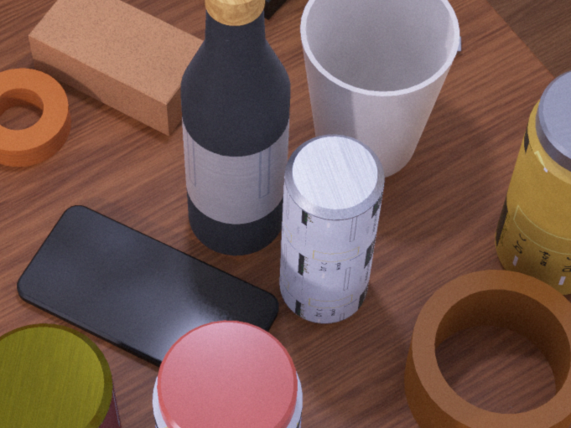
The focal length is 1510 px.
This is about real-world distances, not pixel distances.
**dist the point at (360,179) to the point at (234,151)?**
73 mm

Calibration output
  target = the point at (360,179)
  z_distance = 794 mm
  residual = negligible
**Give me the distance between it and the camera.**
It's 794 mm.

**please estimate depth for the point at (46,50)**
The depth is 958 mm.

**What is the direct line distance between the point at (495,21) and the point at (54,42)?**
It comes to 295 mm.

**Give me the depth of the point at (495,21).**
It's 1015 mm away.

